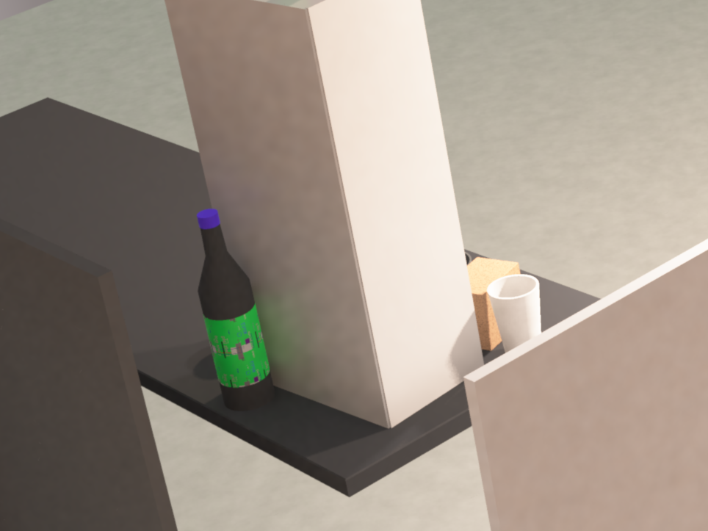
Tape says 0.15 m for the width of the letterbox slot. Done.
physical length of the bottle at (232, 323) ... 0.31 m
